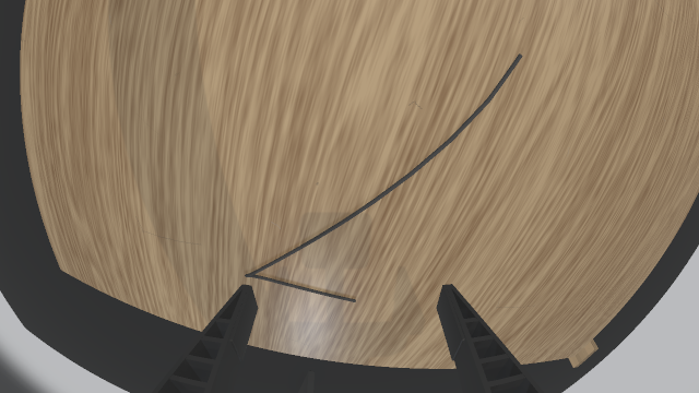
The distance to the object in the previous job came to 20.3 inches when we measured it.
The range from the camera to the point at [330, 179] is 8.4 inches.
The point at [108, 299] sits 59.9 inches from the camera.
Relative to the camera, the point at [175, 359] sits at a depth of 73.8 inches.
